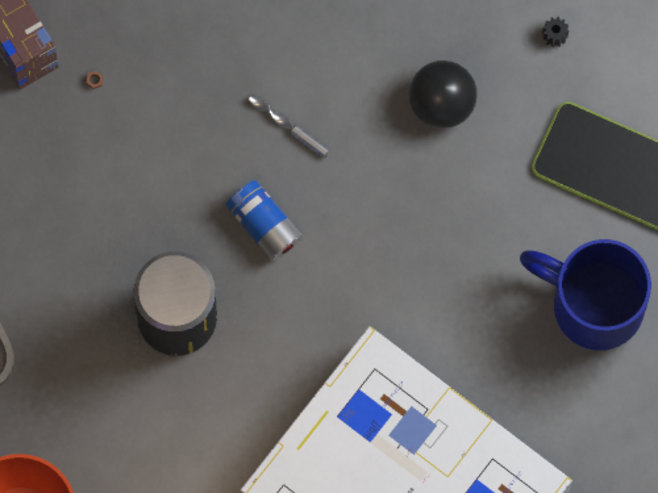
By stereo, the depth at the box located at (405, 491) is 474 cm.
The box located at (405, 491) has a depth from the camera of 474 cm.
